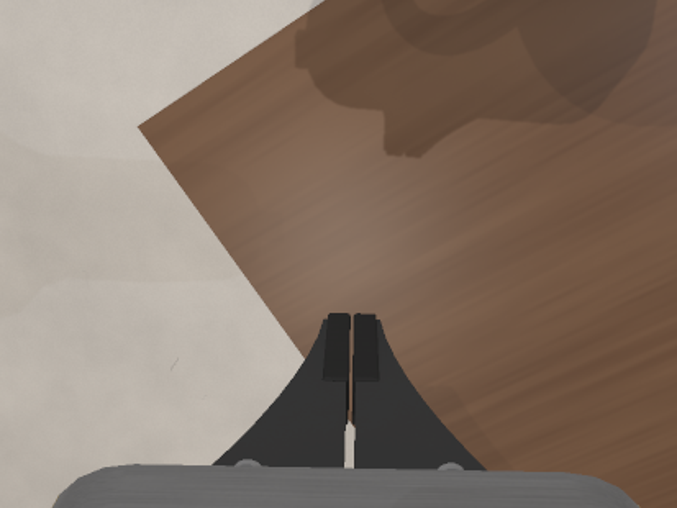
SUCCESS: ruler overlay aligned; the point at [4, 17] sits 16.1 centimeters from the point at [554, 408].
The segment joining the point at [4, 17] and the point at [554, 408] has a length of 16.1 centimeters.
